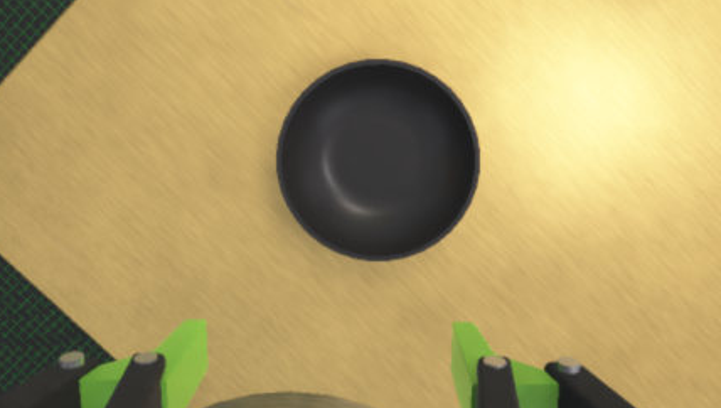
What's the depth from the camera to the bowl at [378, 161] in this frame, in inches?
roughly 15.1 inches
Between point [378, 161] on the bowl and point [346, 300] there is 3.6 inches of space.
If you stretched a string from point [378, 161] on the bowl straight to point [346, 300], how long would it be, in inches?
3.6 inches
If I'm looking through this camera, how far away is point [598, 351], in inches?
roughly 15.9 inches
